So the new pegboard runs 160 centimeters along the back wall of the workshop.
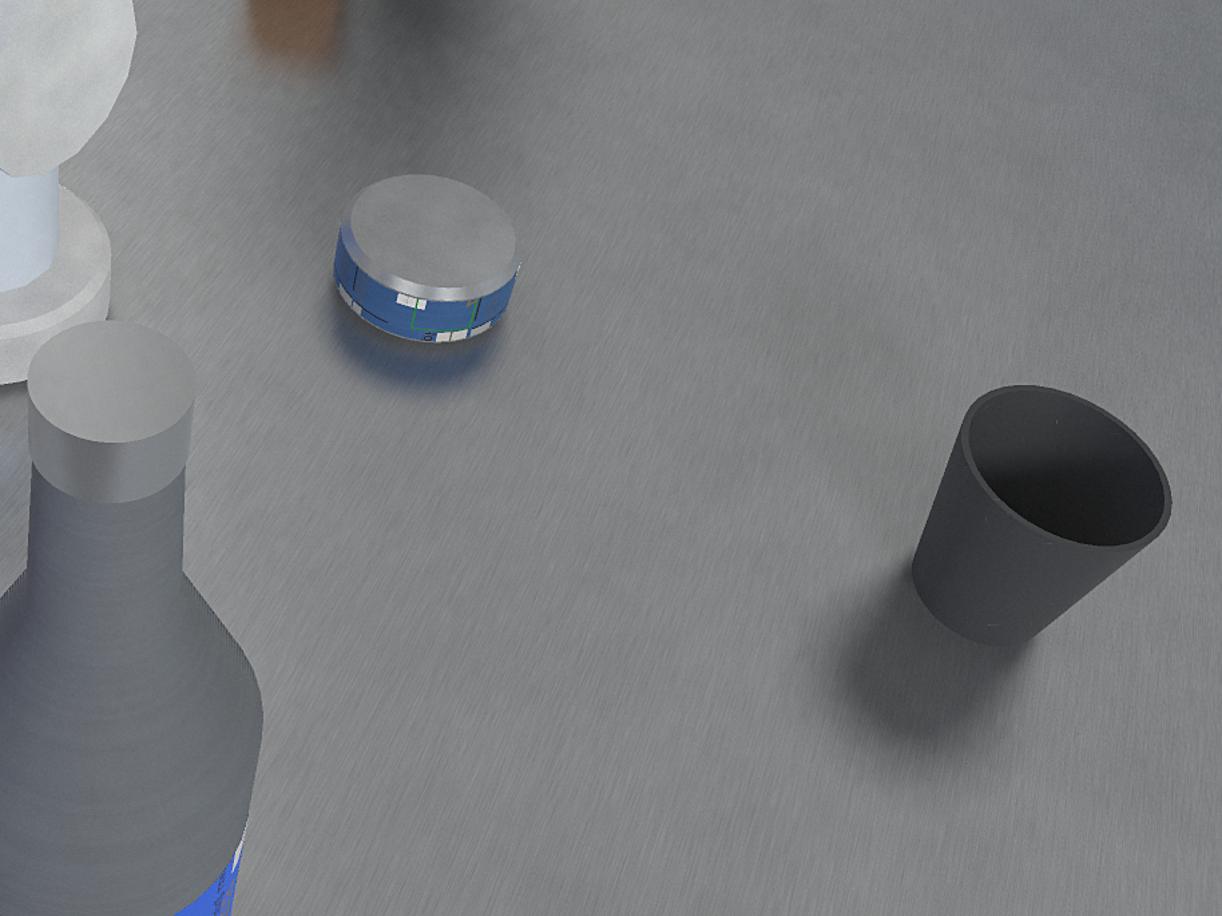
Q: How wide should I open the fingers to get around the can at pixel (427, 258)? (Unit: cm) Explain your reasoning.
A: Distance from the camera ≈ 72.9 cm
Endpoints: (338, 240), (516, 276)
Size in pixels = sqrt((516 - 338)^2 + (276 - 240)^2) = 182 px
Focal length ≈ 1610 px
Physical size = distance from the camera * size in pixels / focal length = 72.9 * 182 / 1610 = 8.2 cm
